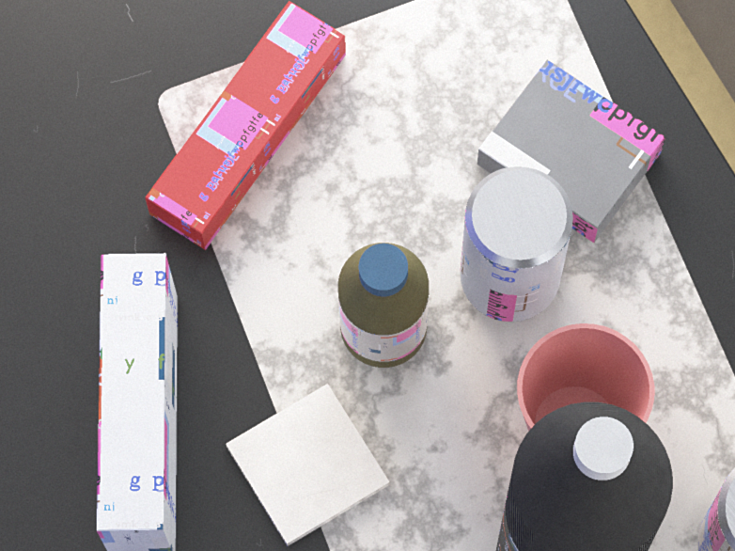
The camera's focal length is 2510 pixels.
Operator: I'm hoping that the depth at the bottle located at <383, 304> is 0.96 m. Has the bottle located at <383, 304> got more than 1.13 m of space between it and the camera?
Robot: Yes
